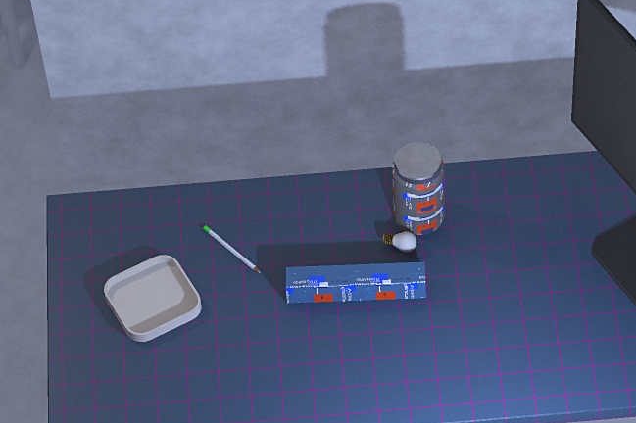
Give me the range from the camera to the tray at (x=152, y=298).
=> Estimated at 4.1 m.
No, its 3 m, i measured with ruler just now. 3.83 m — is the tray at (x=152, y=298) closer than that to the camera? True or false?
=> True
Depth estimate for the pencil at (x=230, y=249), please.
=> 3.04 m.
